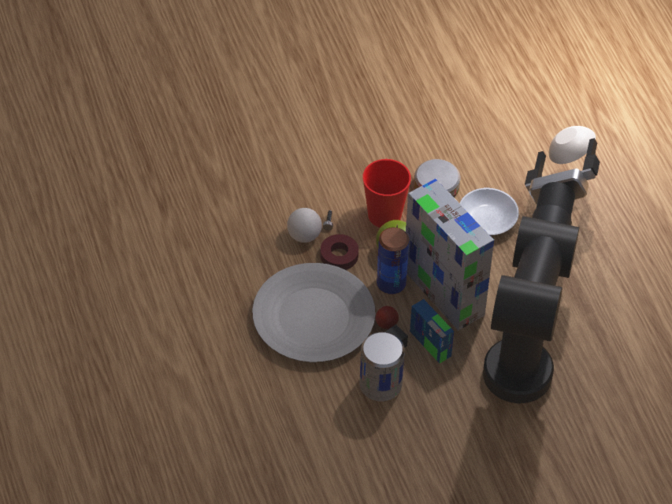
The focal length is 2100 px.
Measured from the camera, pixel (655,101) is 4.06 metres away.
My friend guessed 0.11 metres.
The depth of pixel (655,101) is 4.06 metres.
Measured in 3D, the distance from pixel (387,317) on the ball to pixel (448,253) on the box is 0.17 metres.
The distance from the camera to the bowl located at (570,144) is 3.82 metres.
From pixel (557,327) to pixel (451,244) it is 0.29 metres.
